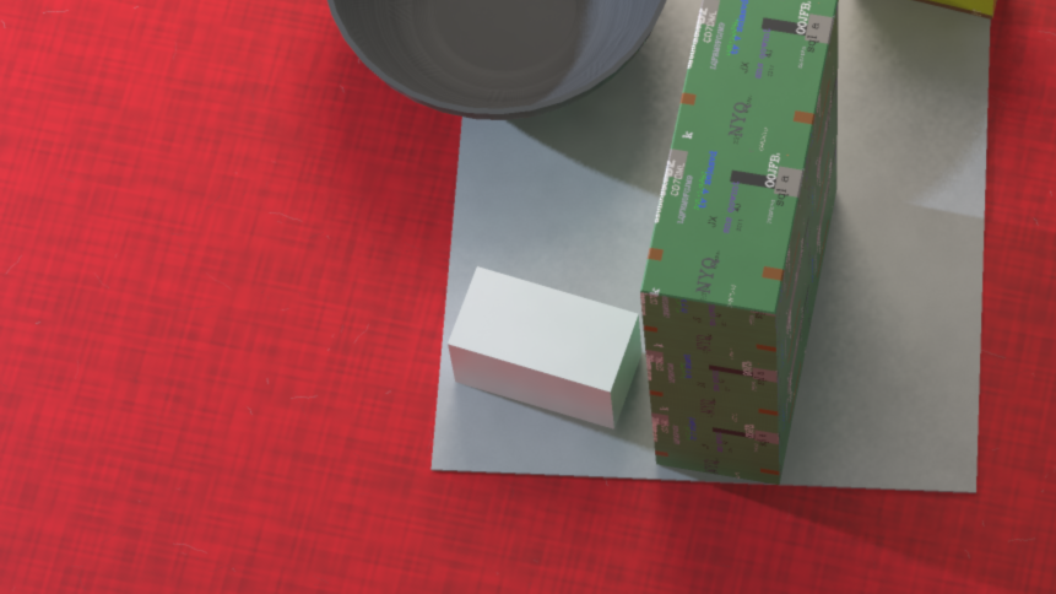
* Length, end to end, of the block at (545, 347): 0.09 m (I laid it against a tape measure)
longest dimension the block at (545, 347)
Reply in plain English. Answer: The overall length of the block at (545, 347) works out to 0.09 m.
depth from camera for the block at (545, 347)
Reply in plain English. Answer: The block at (545, 347) has a depth from the camera of 2.11 m.
